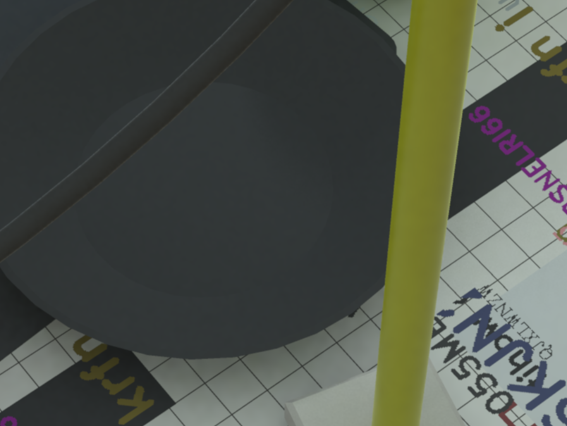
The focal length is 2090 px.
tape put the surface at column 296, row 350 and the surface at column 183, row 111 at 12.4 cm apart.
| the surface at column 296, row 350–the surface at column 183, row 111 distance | 12.4 cm |
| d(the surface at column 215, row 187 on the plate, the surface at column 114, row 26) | 8.7 cm |
